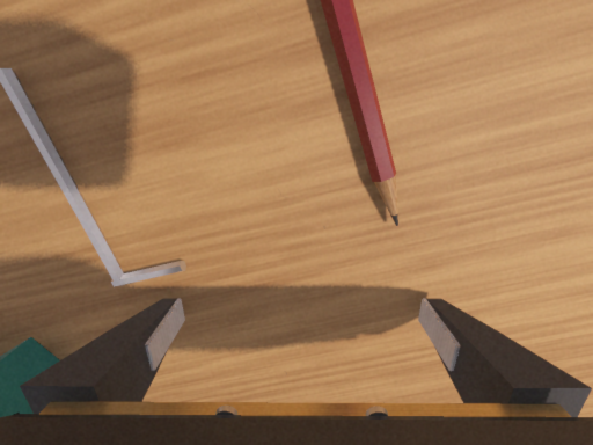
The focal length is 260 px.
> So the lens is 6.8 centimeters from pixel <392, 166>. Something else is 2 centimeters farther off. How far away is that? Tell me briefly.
That would be 8.8 centimeters.
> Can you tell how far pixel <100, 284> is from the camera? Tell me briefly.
8.7 centimeters.
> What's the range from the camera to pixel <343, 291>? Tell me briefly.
The camera is 8.8 centimeters from pixel <343, 291>.
